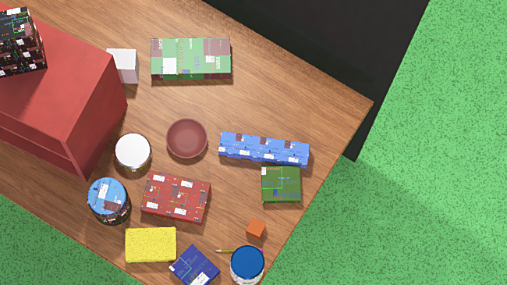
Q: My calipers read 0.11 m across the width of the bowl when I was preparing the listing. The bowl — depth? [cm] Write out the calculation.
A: True size ~ 11.0 cm (from the question)
Opposite edges: (166, 138), (207, 138)
Apparent size = 207 - 166 = 41 px
Focal length ~ 1030 px
Depth = focal length * true size / apparent size = 1030 * 11.0 / 41 = 276.3 cm
